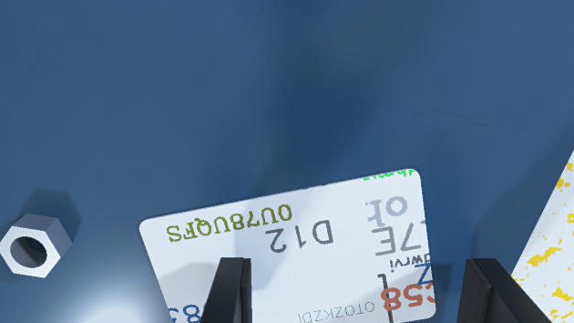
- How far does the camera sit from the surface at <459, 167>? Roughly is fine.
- Close to 14 centimeters.
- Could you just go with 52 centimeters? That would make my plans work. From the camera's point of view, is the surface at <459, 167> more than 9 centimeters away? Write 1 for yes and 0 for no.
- 1
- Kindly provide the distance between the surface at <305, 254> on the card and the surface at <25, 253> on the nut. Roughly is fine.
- It comes to 9 centimeters.
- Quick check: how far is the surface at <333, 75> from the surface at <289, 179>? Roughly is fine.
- About 3 centimeters apart.
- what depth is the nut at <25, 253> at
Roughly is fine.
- 14 centimeters from the camera.
